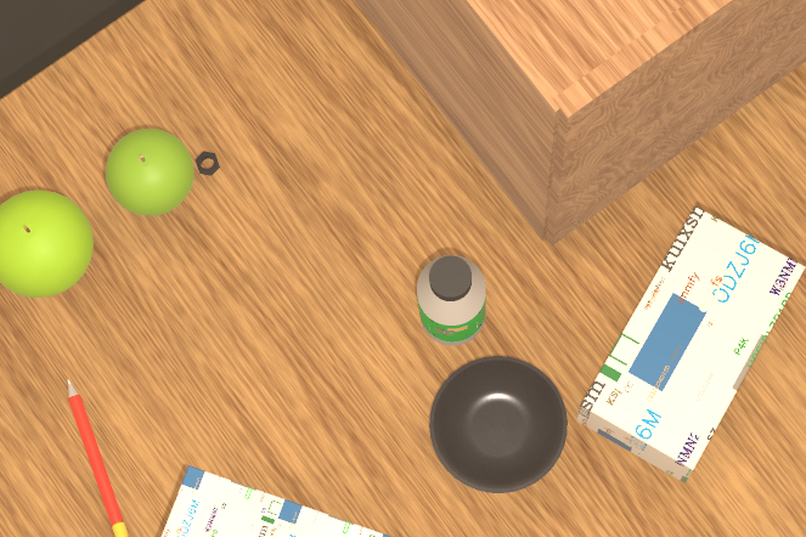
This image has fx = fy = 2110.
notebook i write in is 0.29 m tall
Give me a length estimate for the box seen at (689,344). 0.18 m.
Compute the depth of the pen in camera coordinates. 1.54 m.
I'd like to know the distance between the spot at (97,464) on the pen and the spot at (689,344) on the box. 0.44 m.
